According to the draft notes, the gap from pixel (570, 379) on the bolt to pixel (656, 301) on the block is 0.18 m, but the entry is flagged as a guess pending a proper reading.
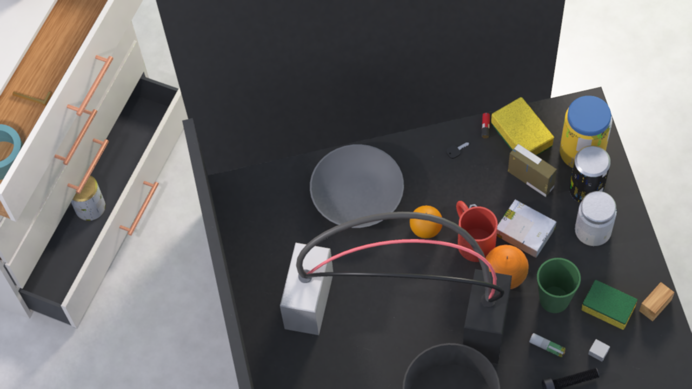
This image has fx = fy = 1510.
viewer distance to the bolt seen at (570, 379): 2.72 m
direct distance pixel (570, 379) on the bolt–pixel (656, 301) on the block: 0.22 m
